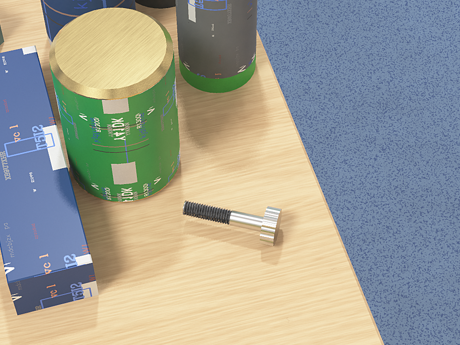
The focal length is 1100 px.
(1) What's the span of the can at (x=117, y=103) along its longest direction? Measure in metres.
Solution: 0.13 meters
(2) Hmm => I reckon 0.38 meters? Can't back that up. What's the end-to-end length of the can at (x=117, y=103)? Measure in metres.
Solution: 0.13 meters
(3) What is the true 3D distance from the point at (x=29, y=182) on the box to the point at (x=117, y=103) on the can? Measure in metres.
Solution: 0.09 meters
